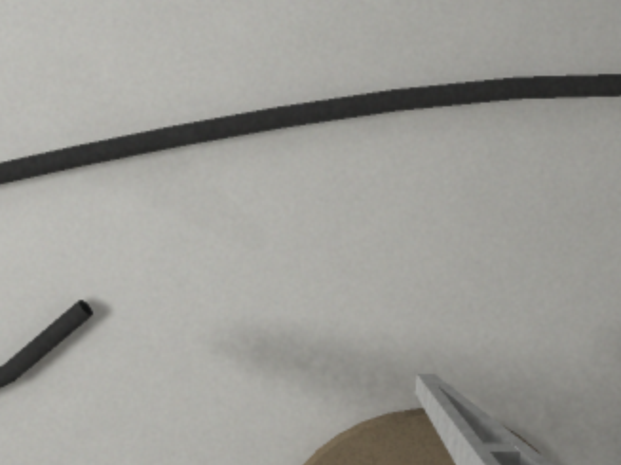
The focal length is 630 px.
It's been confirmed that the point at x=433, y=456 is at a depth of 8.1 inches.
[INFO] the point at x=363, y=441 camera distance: 7.9 inches.
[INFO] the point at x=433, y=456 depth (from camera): 8.1 inches.
